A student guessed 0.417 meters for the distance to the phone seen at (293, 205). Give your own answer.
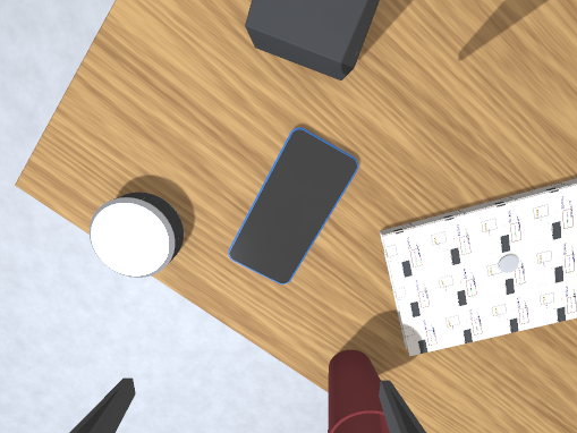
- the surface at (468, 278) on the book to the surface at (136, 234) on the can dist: 0.35 meters.
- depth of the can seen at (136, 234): 0.298 meters.
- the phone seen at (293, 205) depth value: 0.316 meters.
